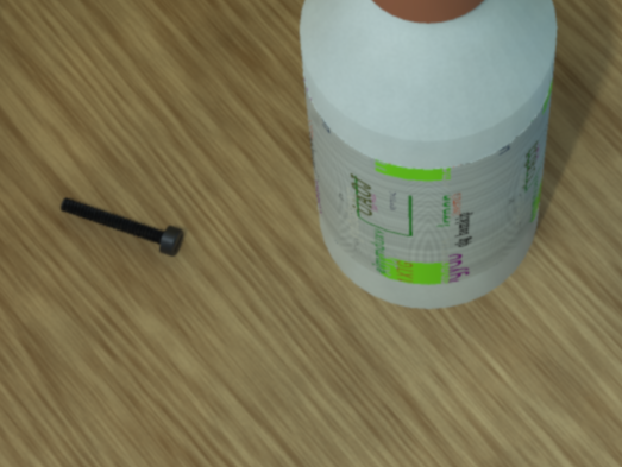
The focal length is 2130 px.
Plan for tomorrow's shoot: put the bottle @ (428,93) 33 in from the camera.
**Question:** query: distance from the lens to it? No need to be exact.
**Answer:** 18 in

